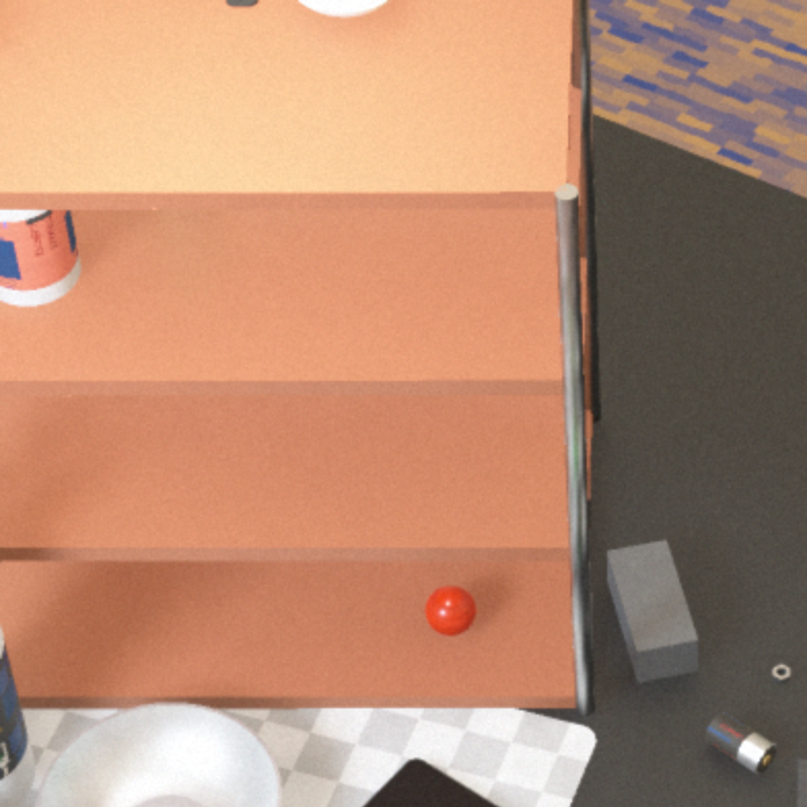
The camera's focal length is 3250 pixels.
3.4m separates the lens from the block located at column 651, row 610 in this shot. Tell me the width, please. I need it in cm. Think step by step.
Depth: about 340.0 cm (your figure)
Edge pixels: (621, 620), (684, 601)
Size in the image = sqrt((684 - 621)^2 + (620 - 601)^2) = 66 px
Real size = depth * size in the image / focal length = 340.0 * 66 / 3250 = 6.9 cm
